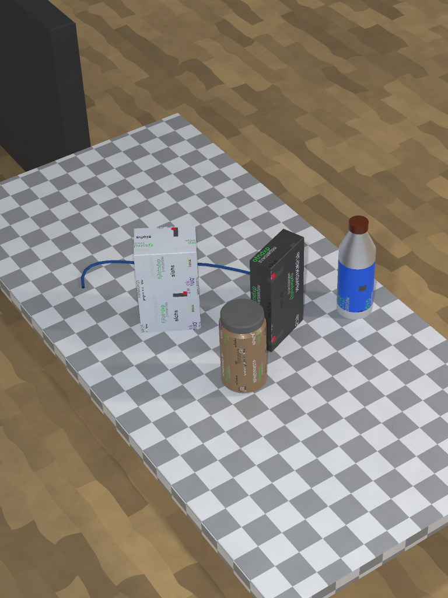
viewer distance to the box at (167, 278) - 1.9 m
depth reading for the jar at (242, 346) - 1.8 m
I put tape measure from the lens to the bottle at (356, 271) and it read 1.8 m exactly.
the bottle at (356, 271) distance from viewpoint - 1.8 m
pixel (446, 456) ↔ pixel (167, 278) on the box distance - 0.5 m
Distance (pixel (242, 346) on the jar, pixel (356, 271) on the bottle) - 0.2 m
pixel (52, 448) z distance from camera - 2.5 m
